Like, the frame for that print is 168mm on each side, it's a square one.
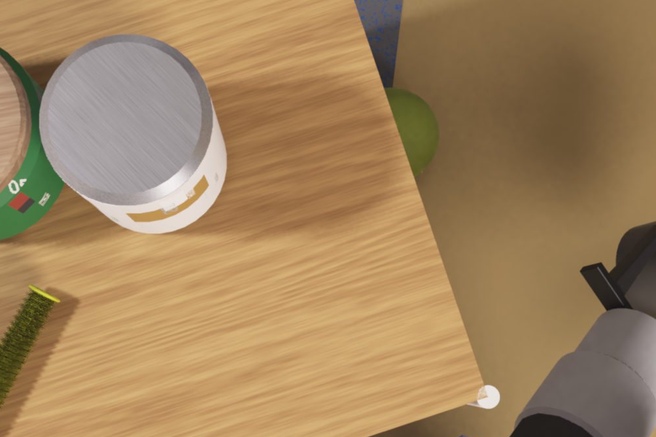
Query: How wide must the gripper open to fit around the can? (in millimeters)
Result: 65mm
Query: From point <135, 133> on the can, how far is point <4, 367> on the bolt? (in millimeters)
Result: 152mm
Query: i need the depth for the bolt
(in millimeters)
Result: 633mm
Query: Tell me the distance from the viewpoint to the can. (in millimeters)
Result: 540mm
